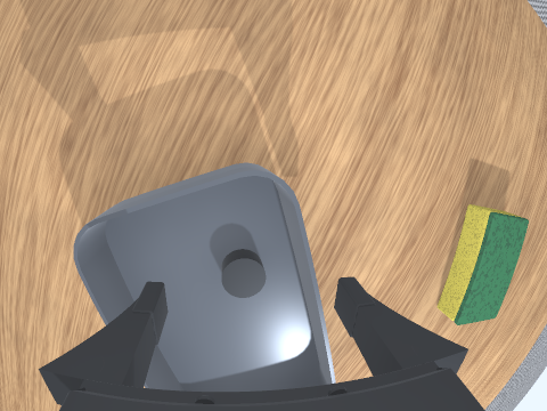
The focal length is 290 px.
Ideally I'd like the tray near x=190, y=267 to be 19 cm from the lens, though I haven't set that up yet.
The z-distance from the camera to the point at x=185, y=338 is 18 cm.
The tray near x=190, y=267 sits 17 cm from the camera.
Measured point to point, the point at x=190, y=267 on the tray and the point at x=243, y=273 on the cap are 3 cm apart.
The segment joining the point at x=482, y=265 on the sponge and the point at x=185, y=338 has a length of 22 cm.
